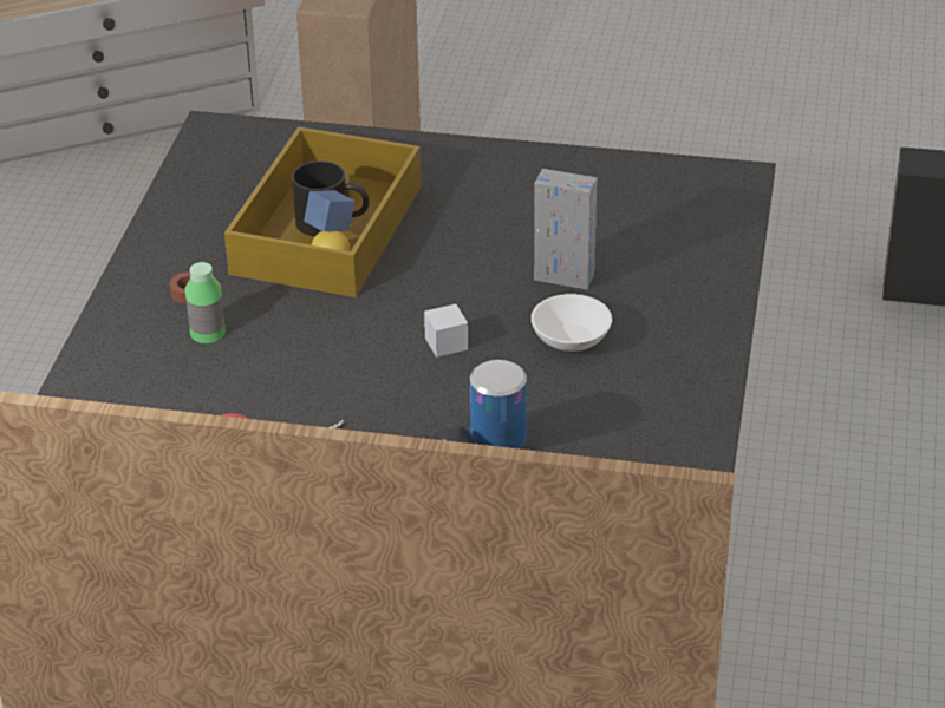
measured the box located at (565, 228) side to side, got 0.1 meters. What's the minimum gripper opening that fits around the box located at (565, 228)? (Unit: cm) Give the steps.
Physical size = 10.0 cm (as stated)
There's nothing to calculate: the width is 10.0 cm.
